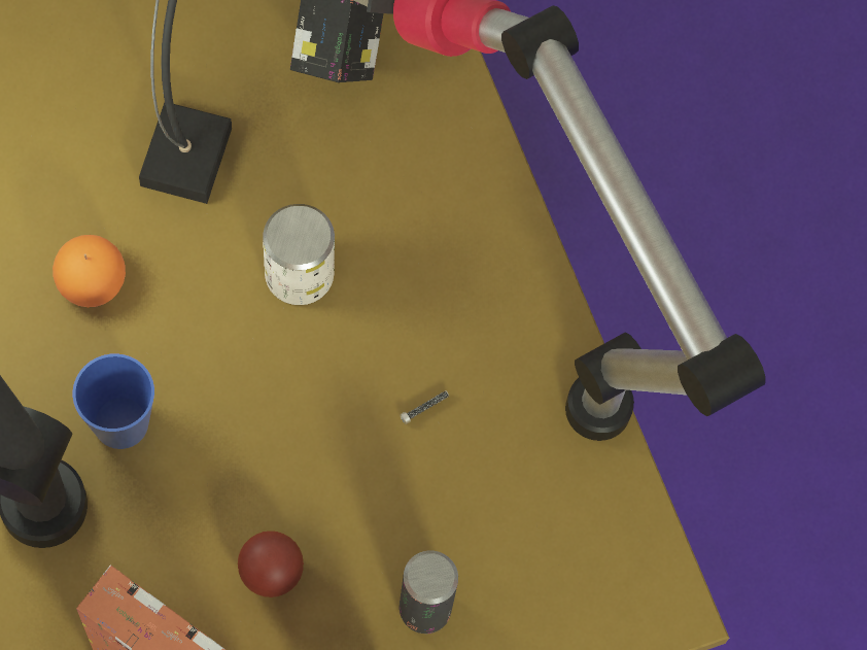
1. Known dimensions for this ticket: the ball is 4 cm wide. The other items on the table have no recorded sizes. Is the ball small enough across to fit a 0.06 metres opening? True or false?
True.
